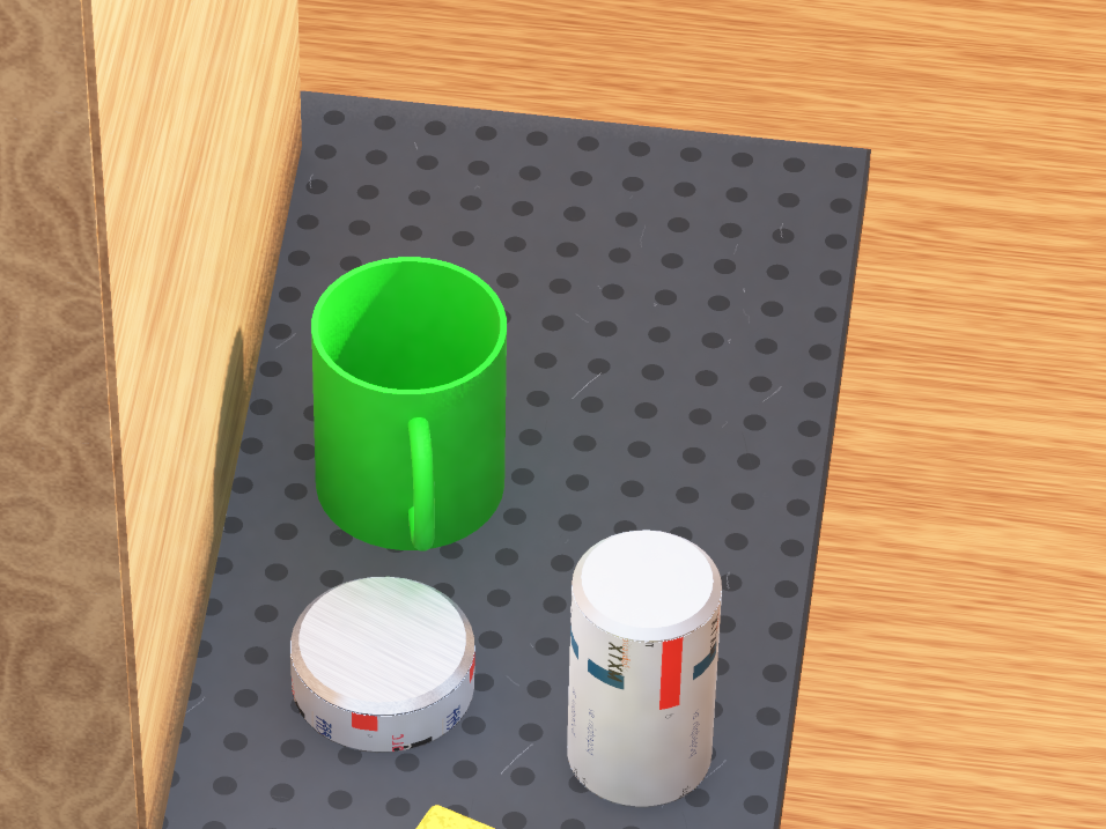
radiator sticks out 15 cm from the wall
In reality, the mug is 9 cm wide.
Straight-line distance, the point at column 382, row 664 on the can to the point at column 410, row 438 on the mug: 11 cm.
